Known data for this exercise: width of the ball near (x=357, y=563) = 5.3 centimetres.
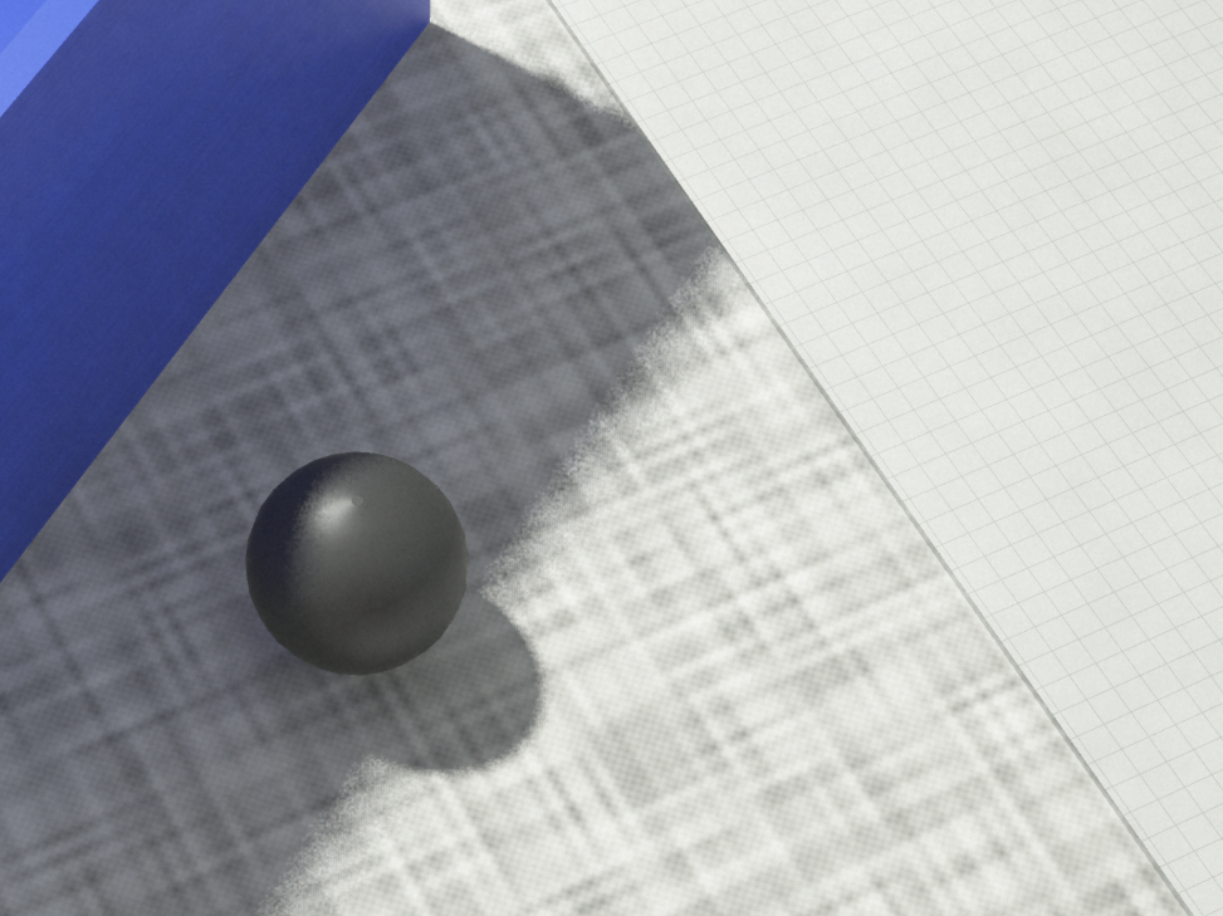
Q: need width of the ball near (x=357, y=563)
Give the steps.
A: Real size ≈ 5.3 cm (as stated)
So the width is 5.3 cm.
